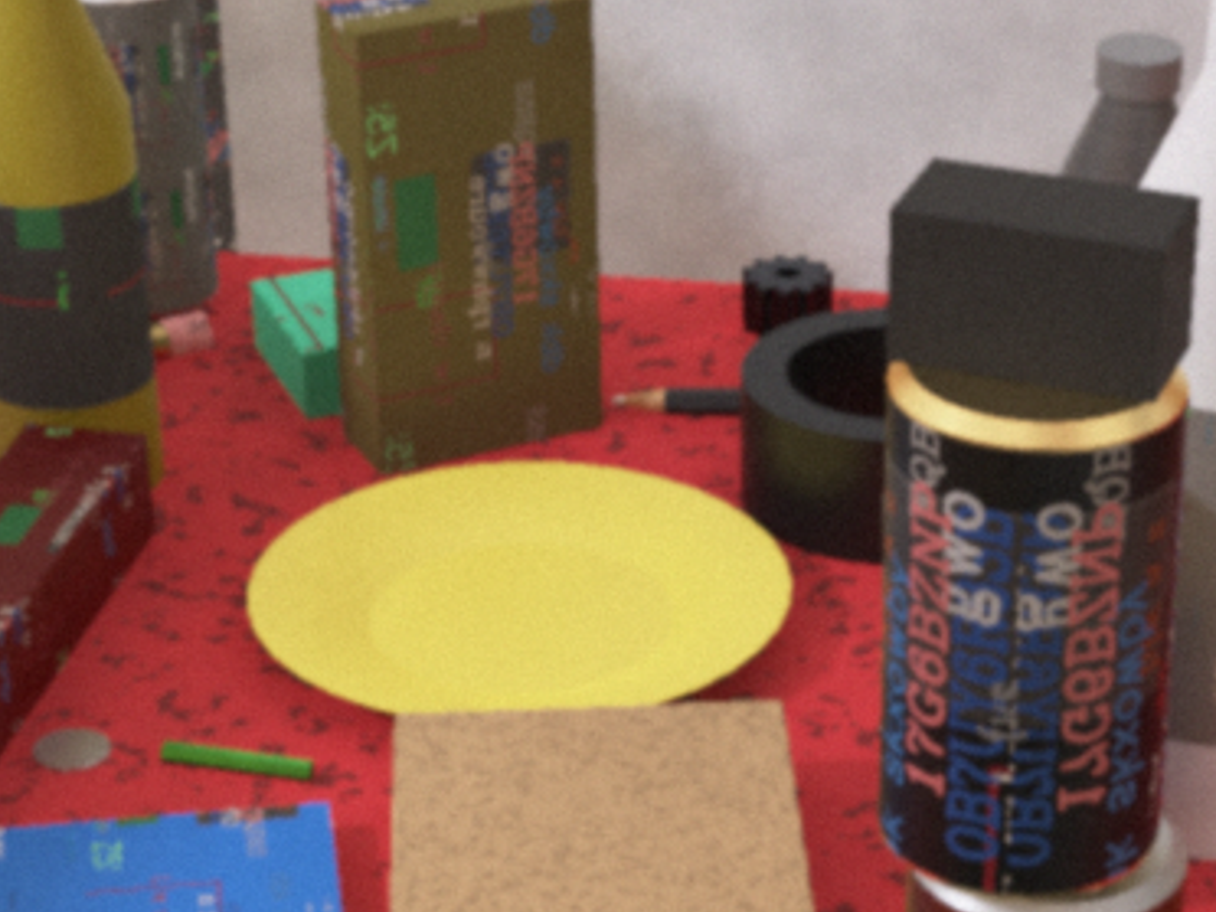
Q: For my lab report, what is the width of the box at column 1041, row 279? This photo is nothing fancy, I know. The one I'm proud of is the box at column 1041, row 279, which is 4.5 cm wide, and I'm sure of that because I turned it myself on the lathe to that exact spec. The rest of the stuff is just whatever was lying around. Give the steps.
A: True size ≈ 4.5 cm (given)
So the width is 4.5 cm.
